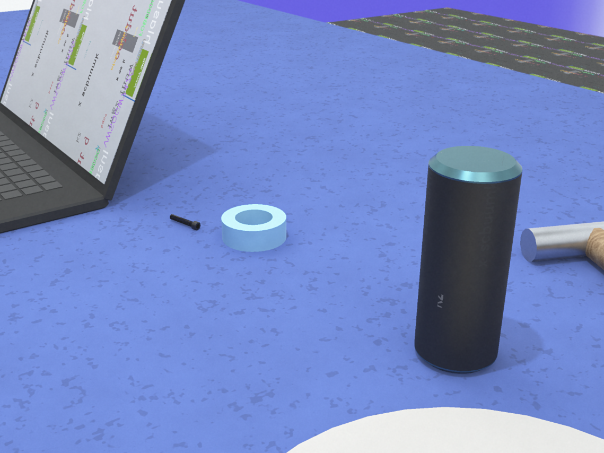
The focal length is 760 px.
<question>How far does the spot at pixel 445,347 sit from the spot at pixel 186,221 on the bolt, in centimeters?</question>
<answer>approximately 28.6 centimetres</answer>
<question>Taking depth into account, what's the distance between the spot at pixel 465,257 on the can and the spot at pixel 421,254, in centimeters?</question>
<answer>approximately 3.6 centimetres</answer>
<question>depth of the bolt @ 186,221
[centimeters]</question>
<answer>approximately 66.9 centimetres</answer>
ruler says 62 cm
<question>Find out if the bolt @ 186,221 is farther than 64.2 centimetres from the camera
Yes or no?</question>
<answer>no</answer>
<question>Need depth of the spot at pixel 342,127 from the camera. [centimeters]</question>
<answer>approximately 86.6 centimetres</answer>
